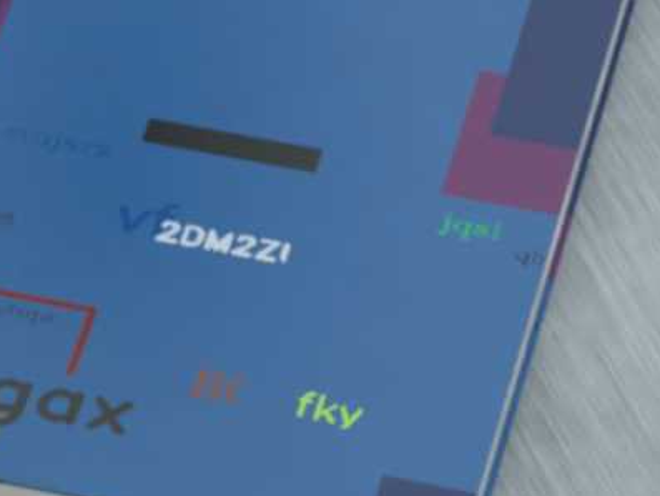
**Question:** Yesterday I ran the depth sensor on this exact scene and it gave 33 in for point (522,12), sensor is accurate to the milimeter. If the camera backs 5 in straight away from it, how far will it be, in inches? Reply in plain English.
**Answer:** It works out to 38 in.

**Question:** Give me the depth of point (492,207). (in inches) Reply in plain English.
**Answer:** Depth: 32 in.

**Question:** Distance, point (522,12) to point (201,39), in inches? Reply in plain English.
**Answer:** I get 2 in.

